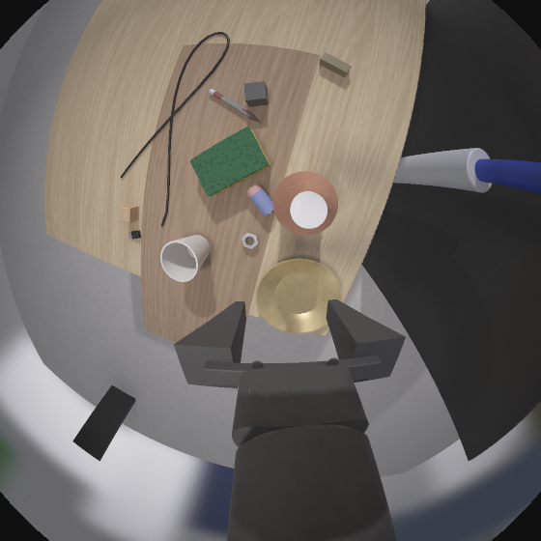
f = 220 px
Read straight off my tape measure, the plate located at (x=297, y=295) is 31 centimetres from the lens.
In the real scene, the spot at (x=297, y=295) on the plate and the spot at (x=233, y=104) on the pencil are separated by 27 centimetres, point to point.
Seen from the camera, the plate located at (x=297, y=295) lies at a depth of 31 centimetres.
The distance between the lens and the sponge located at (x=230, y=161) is 22 centimetres.
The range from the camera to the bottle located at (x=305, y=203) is 13 centimetres.
